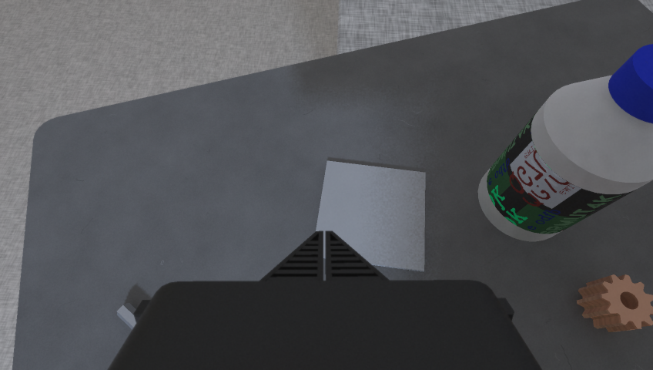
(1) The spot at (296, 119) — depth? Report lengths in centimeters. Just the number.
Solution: 26.6
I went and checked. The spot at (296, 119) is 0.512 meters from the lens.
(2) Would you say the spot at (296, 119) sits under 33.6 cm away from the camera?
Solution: No.
